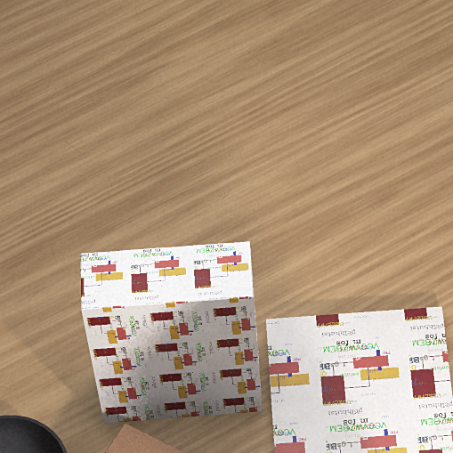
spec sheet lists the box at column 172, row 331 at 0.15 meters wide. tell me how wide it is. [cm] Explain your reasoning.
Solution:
Physical span ≈ 15.0 cm (your figure)
No estimate is needed, so the answer is 15.0 cm.
